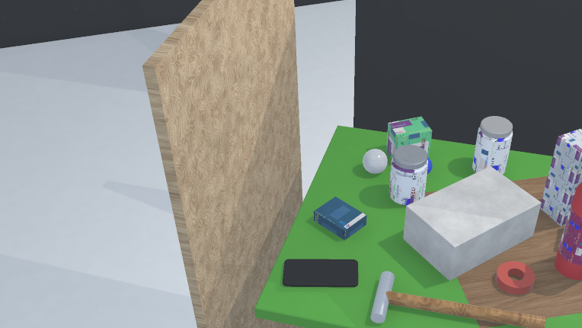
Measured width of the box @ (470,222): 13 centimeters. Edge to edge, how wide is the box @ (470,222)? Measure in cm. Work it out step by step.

Actual size = 13.0 cm, as given
No estimate is needed, so the answer is 13.0 cm.
